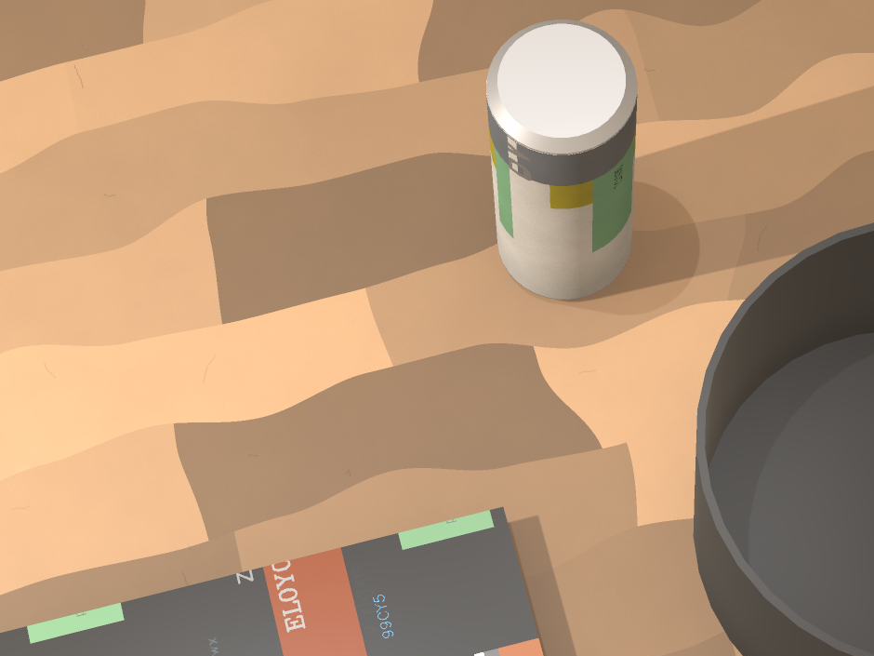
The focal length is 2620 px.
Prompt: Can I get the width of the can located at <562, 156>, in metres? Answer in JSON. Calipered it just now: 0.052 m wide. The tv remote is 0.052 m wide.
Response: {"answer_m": 0.052}

